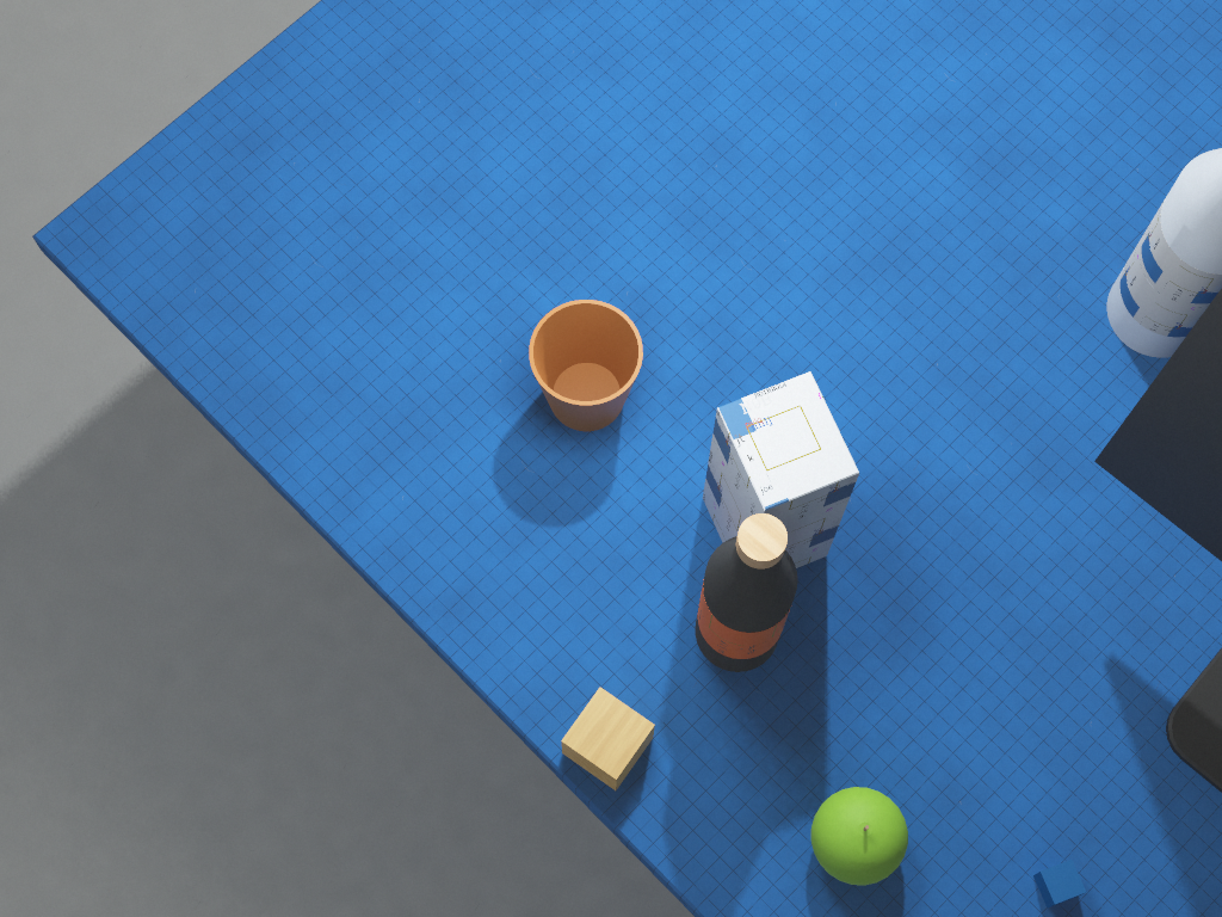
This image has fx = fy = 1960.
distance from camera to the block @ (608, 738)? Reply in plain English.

I'd estimate 132 centimetres.

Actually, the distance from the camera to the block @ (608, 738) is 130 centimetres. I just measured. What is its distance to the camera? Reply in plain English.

It's 130 centimetres, as stated.

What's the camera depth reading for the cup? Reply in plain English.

The depth is 143 centimetres.

